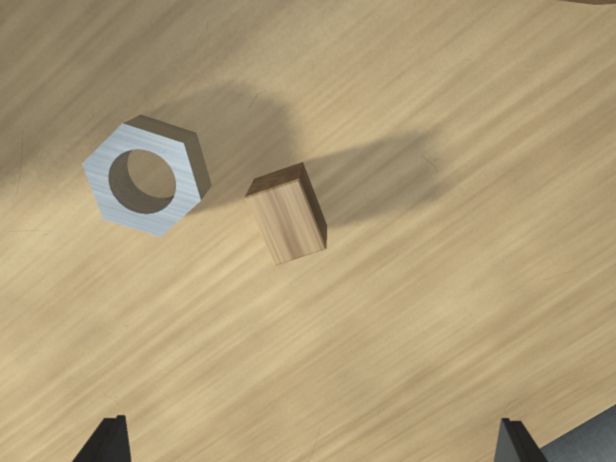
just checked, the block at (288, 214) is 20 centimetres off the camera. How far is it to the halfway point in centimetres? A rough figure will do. 10
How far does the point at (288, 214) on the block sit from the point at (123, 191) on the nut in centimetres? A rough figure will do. 7
